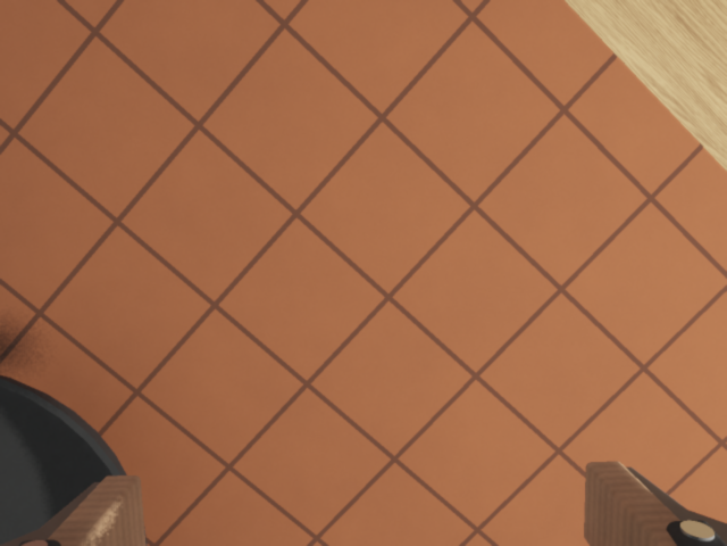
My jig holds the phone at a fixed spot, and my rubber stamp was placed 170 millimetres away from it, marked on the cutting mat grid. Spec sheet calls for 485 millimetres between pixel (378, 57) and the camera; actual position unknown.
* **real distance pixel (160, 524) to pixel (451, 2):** 278 millimetres
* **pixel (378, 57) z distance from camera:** 228 millimetres
